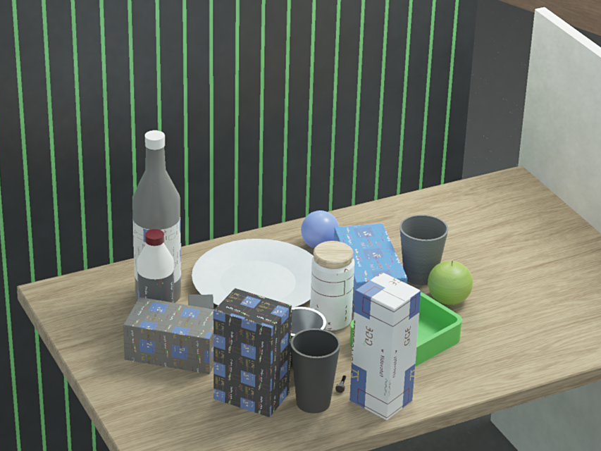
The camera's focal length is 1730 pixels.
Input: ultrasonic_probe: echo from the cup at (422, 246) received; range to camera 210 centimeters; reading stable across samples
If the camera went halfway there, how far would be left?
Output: 105 centimeters
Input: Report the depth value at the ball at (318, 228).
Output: 217 centimeters
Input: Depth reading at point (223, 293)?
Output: 211 centimeters
